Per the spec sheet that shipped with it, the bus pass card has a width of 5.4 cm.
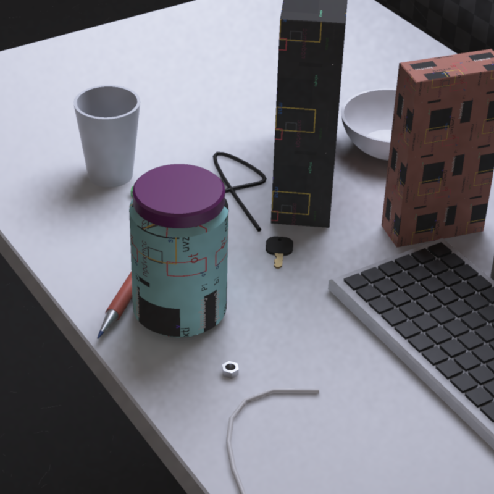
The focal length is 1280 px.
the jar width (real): 8.1 cm
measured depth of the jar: 104.3 cm
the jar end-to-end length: 14.8 cm
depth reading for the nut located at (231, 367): 107.5 cm
